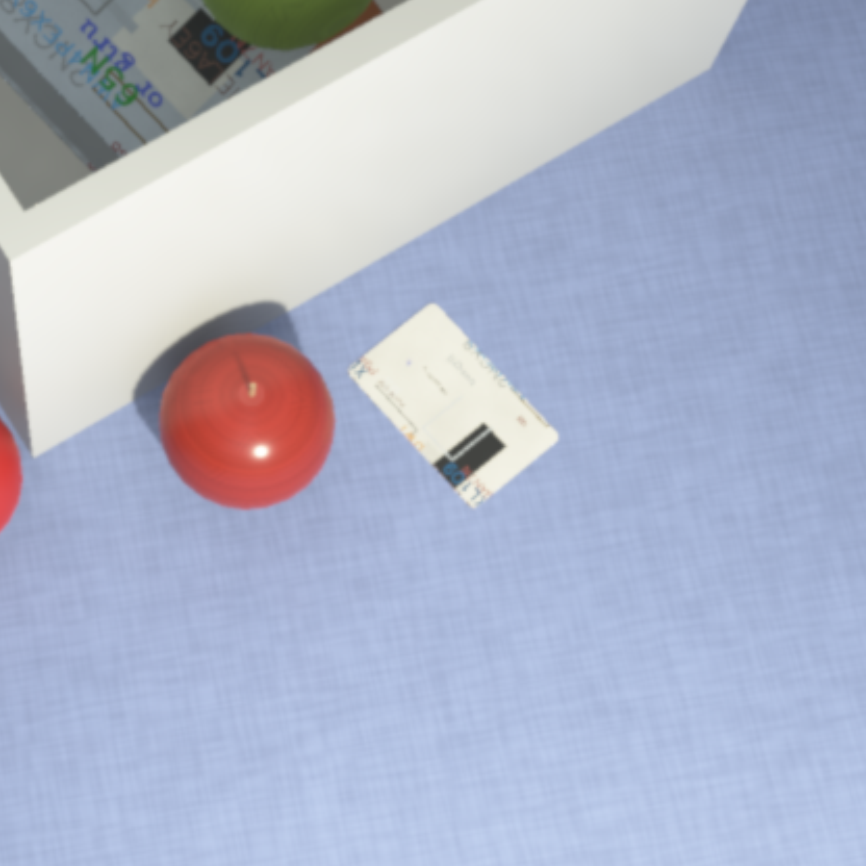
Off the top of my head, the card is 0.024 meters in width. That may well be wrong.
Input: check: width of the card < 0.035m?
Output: No
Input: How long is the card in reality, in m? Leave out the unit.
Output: 0.085
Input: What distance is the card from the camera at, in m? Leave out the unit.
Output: 0.958
